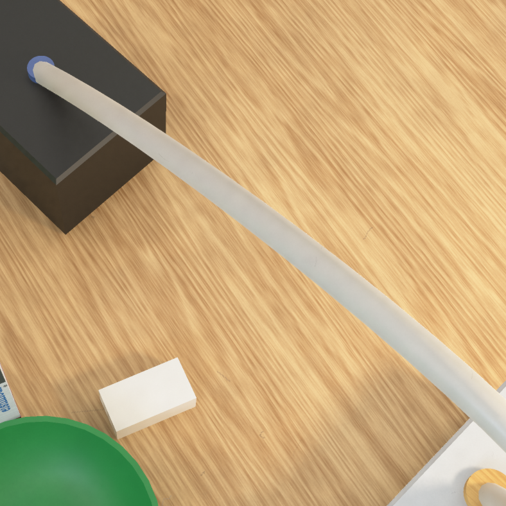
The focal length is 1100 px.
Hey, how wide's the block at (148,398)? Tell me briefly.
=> For the block at (148,398), the width is 2.7 centimeters.
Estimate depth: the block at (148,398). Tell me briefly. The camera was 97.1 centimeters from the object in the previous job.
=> The distance between the lens and the block at (148,398) is 57.9 centimeters.
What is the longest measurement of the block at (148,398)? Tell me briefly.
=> Along its longest axis, the block at (148,398) measures 4.6 centimeters.
